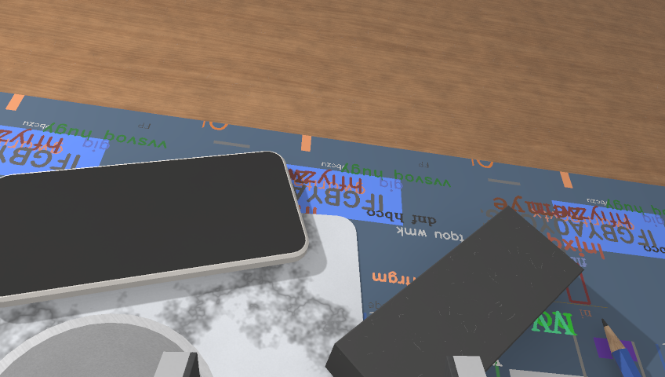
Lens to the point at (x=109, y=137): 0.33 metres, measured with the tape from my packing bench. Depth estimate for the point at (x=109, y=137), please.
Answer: 0.33 metres
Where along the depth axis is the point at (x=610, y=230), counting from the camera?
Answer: ~0.352 metres
